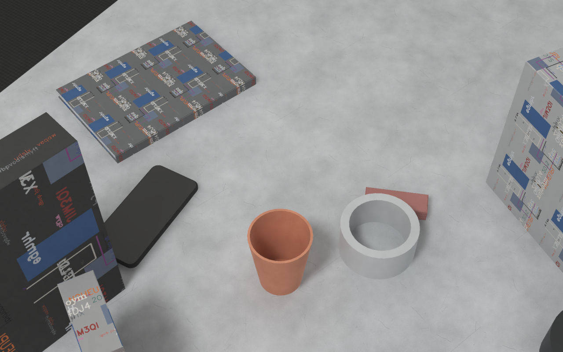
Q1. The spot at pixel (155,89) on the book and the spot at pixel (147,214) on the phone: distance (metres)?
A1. About 0.222 meters.

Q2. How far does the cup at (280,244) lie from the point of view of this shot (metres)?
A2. About 0.935 meters.

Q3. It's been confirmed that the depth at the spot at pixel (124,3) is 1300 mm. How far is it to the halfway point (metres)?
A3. 0.65 meters.

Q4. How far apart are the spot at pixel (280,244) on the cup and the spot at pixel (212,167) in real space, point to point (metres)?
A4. About 0.182 meters.

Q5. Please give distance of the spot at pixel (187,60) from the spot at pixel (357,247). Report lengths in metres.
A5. About 0.442 meters.

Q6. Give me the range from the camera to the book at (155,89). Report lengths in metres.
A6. About 1.147 meters.

